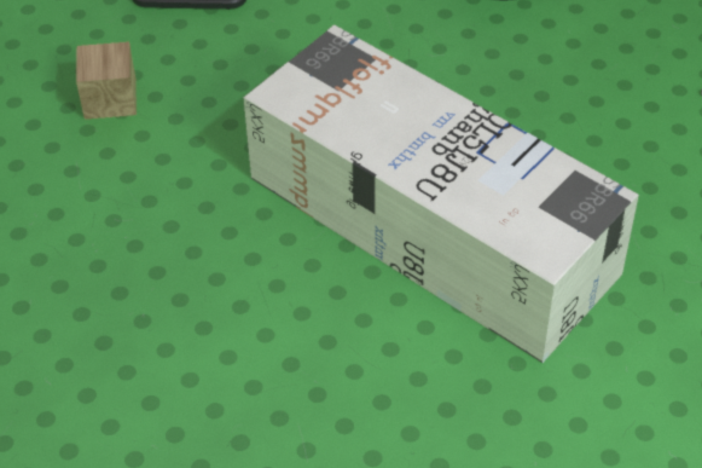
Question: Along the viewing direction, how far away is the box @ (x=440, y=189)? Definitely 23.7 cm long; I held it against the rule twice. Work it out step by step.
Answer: Physical size ≈ 23.7 cm (your figure)
Edges: (270, 76), (607, 289)
Size in the image = √((607 − 270)² + (289 − 76)²) = 399 px
Focal length ≈ 1440 px
Depth = focal length × physical size ÷ size in the image = 1440 × 23.7 ÷ 399 = 85.5 cm
